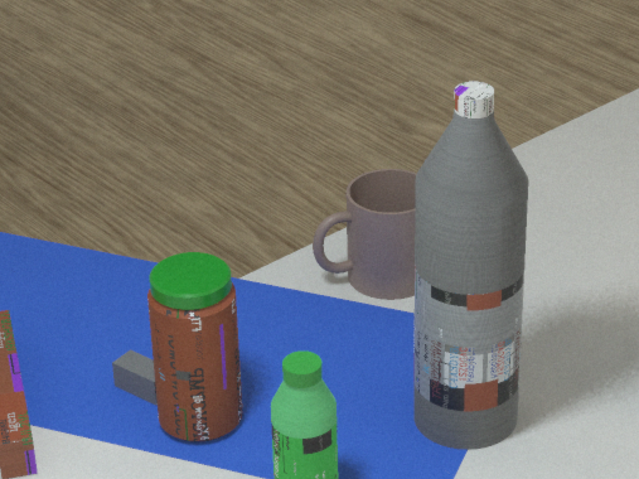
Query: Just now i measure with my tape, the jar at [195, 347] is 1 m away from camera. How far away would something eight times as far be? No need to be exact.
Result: Going by the figure you gave, it's 8 m.
